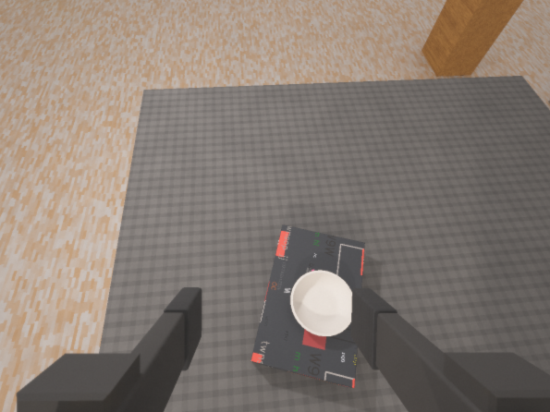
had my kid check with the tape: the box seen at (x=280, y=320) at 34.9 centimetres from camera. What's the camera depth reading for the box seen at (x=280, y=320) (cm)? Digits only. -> 34.9
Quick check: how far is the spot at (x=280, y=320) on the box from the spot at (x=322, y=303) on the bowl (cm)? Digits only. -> 5.4
